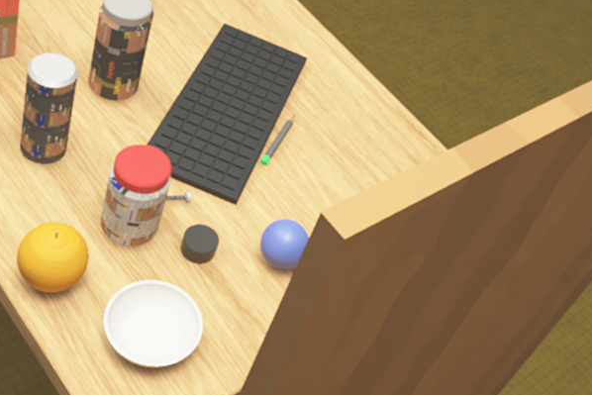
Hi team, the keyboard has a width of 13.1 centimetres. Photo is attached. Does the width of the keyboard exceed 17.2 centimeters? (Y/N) N
